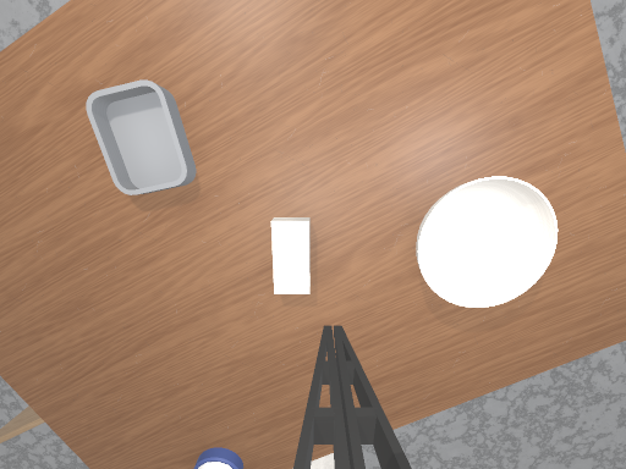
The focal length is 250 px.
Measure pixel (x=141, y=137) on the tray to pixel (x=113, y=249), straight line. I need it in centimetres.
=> 17.7 cm
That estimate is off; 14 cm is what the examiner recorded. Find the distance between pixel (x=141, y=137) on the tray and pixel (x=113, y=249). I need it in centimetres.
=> 14 cm
